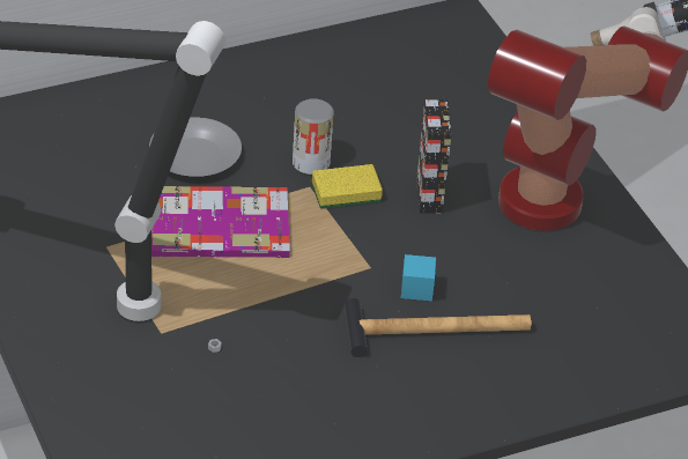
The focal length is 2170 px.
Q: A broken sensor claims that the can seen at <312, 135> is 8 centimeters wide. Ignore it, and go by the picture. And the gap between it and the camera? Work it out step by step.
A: Actual span: about 6.4 cm
Edges: (293, 135), (330, 137)
Apparent span = sqrt((330 - 293)^2 + (137 - 135)^2) = 37 px
Distance from the camera = focal length * actual span / apparent span = 2170 * 6.4 / 37 = 375.4 cm
